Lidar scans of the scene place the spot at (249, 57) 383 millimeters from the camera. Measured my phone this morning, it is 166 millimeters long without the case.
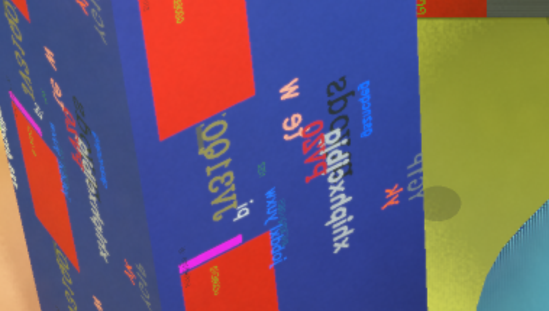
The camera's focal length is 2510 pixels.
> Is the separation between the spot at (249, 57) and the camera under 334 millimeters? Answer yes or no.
No.
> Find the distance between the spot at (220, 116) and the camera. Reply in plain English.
Depth: 388 millimeters.
